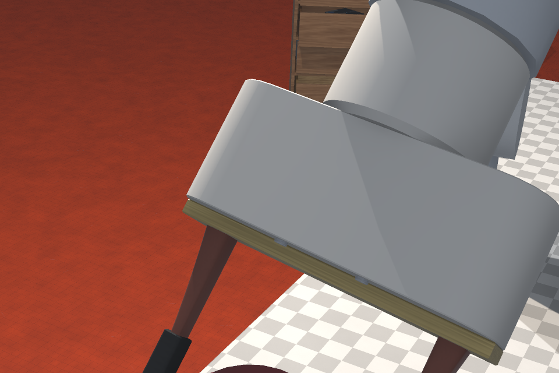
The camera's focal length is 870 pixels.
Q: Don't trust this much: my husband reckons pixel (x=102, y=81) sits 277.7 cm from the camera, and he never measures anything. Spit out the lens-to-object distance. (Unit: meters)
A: roughly 3.272 meters
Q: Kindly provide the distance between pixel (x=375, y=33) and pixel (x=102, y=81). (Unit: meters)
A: roughly 3.053 meters
